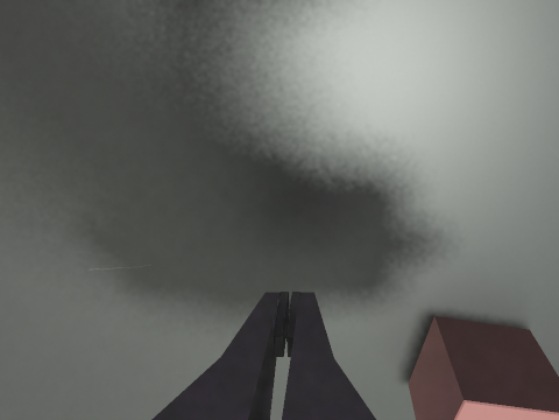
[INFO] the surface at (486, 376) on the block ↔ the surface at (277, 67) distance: 10.5 centimeters
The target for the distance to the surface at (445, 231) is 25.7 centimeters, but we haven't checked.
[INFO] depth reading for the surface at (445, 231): 12.3 centimeters
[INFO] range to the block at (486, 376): 11.6 centimeters
